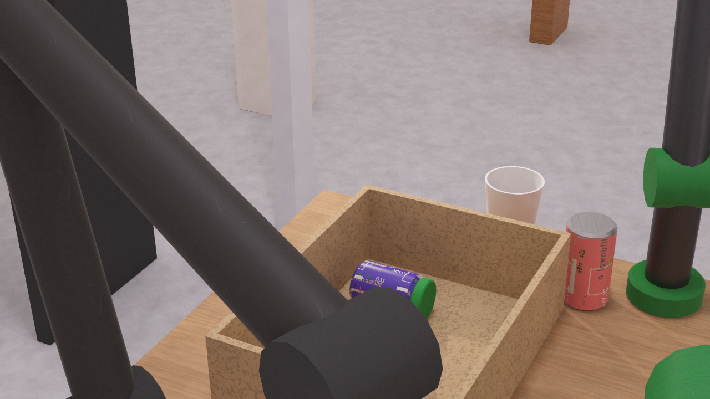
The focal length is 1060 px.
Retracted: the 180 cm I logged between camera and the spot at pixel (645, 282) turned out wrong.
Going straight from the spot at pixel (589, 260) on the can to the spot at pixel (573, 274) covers 3.3 cm.
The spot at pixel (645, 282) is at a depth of 143 cm.
